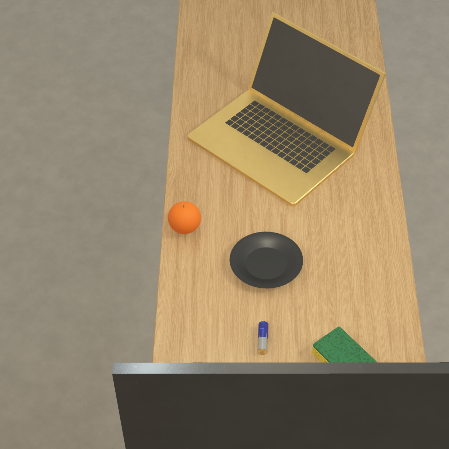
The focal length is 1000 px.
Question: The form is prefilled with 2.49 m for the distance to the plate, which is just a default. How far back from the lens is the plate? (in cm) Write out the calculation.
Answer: Actual size: about 16.1 cm
Edge pixels: (229, 259), (303, 259)
Size in pixels = 303 - 229 = 74 px
Distance from the camera = focal length * actual size / size in pixels = 1000 * 16.1 / 74 = 217.6 cm
